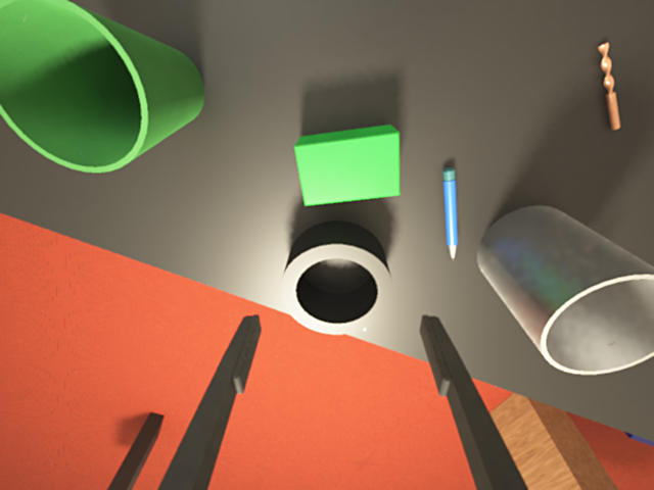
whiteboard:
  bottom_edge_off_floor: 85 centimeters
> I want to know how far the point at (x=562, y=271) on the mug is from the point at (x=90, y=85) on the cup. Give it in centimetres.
About 34.4 centimeters.
